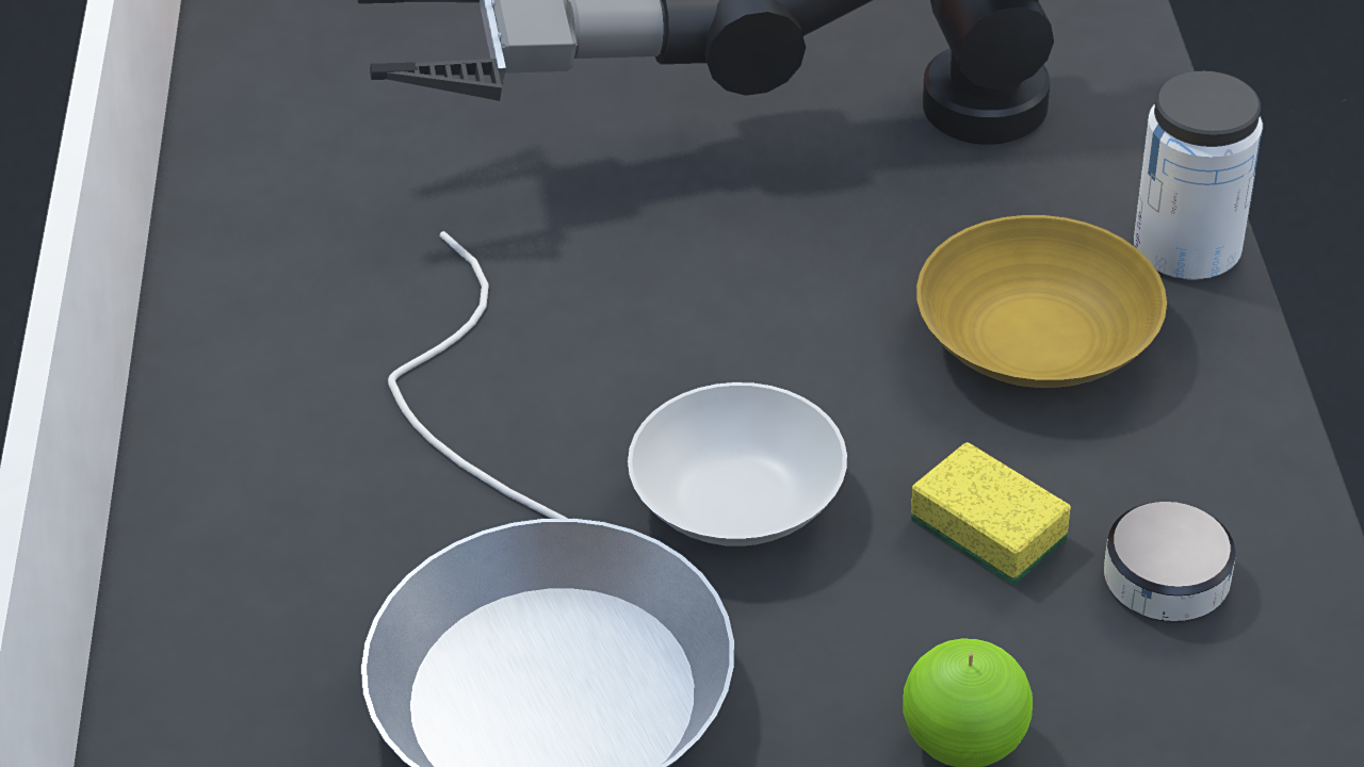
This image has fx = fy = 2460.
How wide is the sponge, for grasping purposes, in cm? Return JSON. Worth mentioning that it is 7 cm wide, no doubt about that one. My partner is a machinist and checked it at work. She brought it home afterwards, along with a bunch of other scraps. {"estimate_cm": 7}
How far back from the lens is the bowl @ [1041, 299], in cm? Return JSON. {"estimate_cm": 195}
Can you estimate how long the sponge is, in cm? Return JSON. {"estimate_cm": 10}
